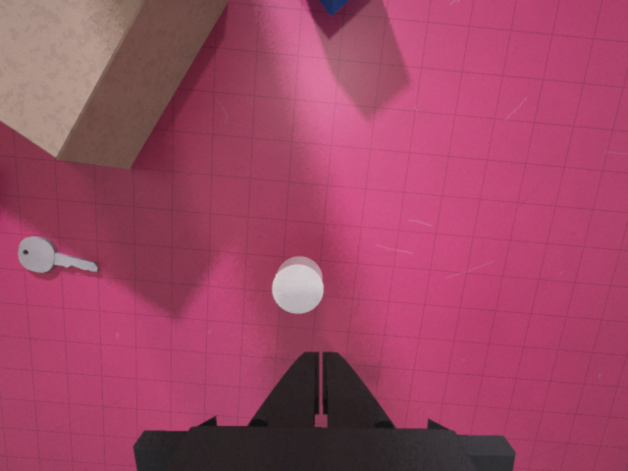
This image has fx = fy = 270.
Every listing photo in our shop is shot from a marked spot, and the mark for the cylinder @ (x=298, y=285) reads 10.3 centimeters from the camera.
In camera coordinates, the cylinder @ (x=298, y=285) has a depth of 10.3 centimeters.
